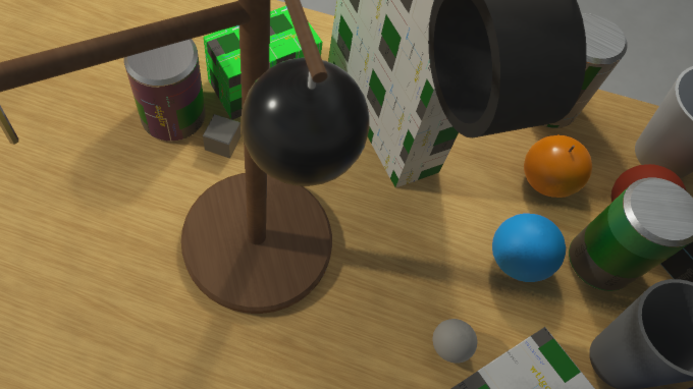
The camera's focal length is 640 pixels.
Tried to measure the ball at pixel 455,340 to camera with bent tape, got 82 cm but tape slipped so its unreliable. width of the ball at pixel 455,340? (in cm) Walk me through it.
Distance ~ 58.4 cm
Opposite edges: (433, 340), (476, 340)
Size in the image = 476 - 433 = 43 px
Physical size = distance * size in the image / focal length = 58.4 * 43 / 640 = 3.9 cm
